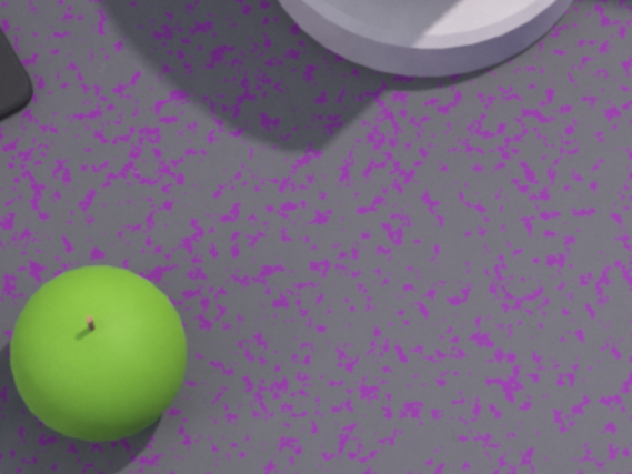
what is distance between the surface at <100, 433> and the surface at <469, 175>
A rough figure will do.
19 cm
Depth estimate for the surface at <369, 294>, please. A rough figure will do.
96 cm
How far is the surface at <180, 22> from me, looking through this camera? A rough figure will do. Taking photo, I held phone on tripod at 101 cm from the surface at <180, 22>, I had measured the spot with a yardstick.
101 cm
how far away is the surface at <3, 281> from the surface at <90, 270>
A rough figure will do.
7 cm
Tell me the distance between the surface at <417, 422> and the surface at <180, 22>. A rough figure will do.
20 cm
